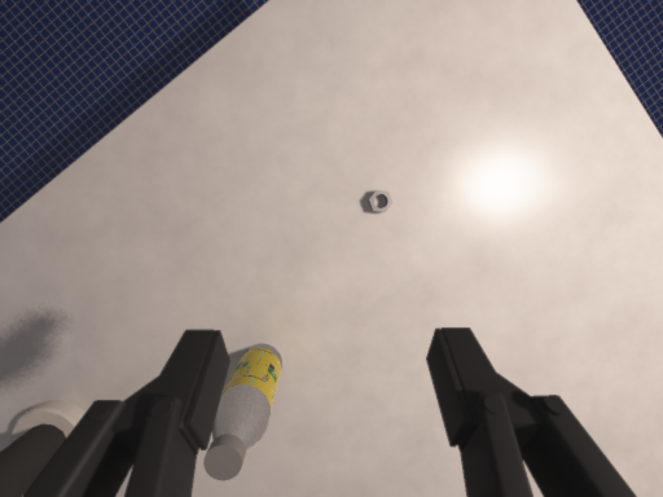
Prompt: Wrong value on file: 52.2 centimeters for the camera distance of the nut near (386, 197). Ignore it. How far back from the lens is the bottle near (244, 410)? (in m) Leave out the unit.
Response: 0.292

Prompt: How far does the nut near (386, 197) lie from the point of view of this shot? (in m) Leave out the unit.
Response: 0.397

